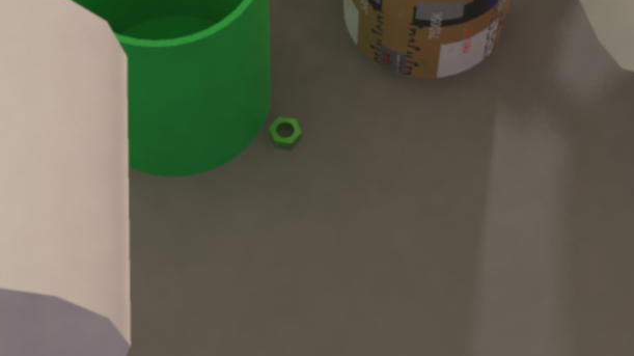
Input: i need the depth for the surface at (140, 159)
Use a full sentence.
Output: The surface at (140, 159) sits 74.5 cm from the camera.
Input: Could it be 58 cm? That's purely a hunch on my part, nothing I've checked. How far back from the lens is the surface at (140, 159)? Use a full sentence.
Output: The camera depth at the surface at (140, 159) is 74.5 cm.
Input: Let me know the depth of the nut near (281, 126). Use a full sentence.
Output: The distance between the lens and the nut near (281, 126) is 76.4 cm.
